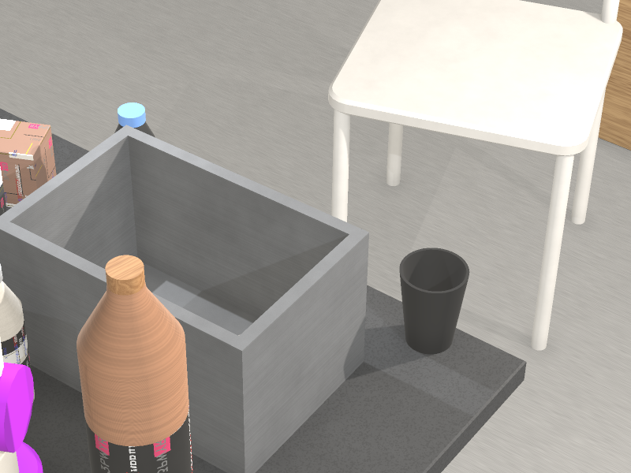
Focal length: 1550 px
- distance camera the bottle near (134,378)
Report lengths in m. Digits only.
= 1.23
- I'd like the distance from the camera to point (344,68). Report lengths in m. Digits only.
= 2.65
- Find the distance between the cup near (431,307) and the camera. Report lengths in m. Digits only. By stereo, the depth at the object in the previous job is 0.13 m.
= 1.54
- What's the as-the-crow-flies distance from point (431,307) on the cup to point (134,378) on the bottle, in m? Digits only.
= 0.41
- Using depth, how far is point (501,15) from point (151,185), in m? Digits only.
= 1.33
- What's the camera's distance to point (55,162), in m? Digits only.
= 1.83
